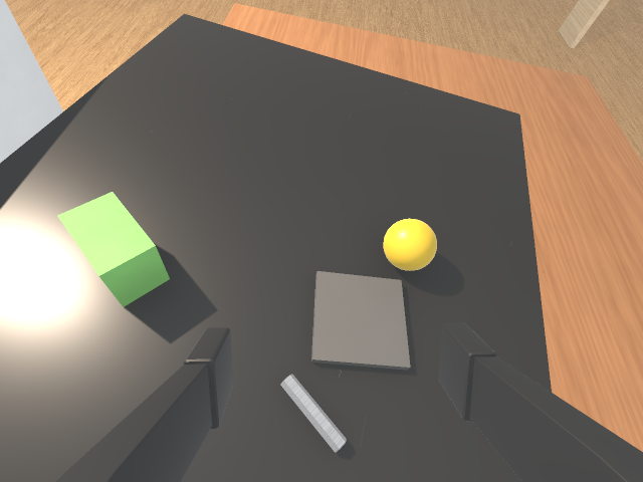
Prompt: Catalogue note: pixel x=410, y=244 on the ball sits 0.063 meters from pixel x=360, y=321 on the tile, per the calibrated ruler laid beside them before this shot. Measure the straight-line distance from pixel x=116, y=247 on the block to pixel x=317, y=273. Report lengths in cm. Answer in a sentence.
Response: It comes to 12.6 centimeters.

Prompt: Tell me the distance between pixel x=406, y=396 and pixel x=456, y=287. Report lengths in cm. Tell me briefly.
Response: 9.4 centimeters

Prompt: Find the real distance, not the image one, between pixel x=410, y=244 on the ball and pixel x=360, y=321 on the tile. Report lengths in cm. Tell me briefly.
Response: 6.3 centimeters

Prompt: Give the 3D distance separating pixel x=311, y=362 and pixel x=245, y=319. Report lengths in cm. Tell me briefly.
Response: Straight line: 5.1 centimeters.

